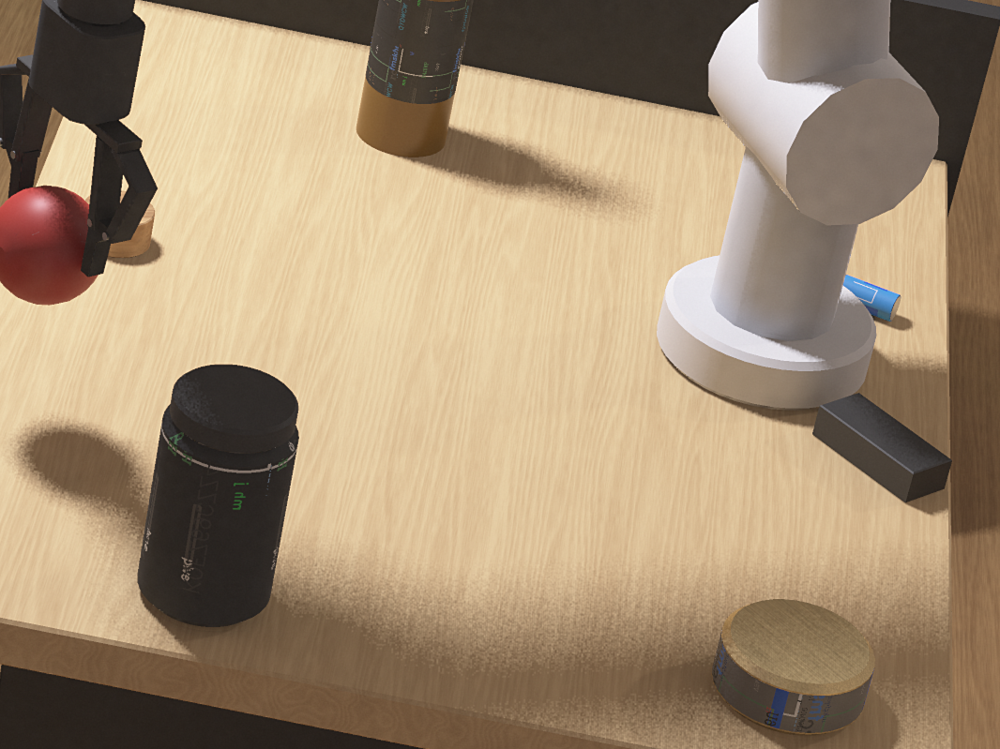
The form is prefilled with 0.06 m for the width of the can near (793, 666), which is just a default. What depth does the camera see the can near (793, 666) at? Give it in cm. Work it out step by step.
Physical size ≈ 8.3 cm
Opposite edges: (718, 647), (867, 686)
Size in the image = √((867 - 718)² + (686 - 647)²) = 154 px
Focal length ≈ 4110 px
Distance = focal length · physical size / size in the image = 4110 · 8.3 / 154 = 221.5 cm
